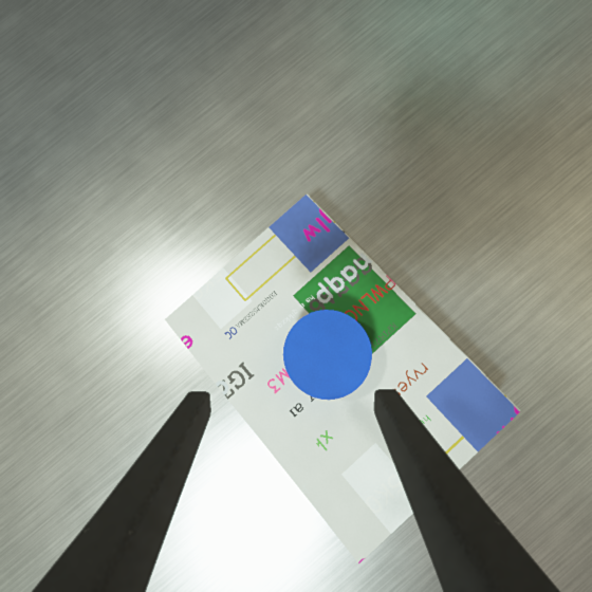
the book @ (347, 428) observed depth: 19 centimeters
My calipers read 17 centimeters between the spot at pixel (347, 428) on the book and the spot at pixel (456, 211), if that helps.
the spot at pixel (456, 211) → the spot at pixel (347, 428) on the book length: 17 centimeters
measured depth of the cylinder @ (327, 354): 17 centimeters
